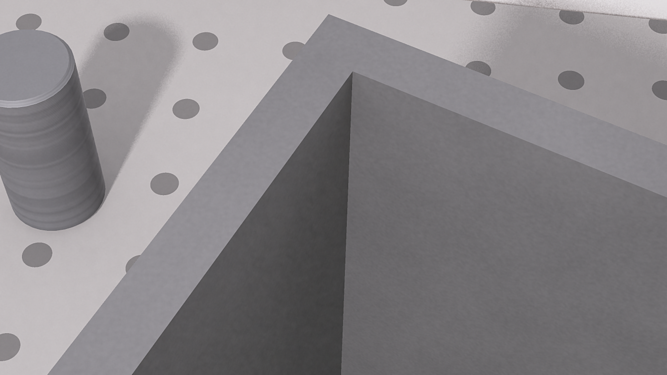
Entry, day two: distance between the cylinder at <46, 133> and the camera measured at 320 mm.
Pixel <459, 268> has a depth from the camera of 190 mm.
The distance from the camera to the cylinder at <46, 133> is 320 mm.
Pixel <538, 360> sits 199 mm from the camera.
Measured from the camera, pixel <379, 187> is 185 mm away.
